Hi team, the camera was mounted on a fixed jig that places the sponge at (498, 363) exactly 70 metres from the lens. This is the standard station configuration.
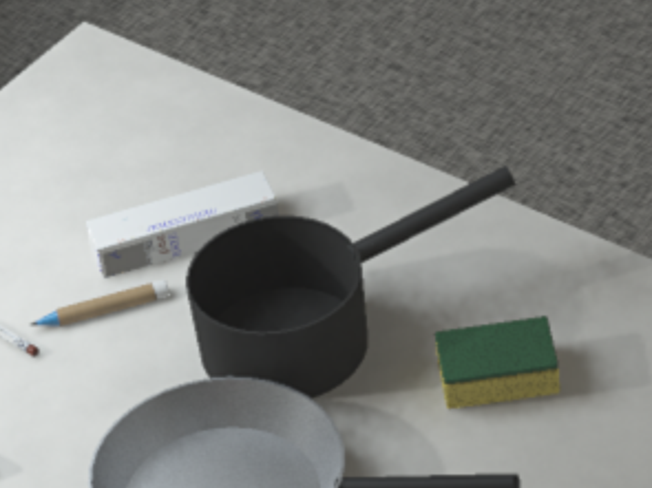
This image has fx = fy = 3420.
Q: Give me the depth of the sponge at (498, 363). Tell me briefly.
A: About 3.23 metres, going by the photo. Is 70 metres a typo?
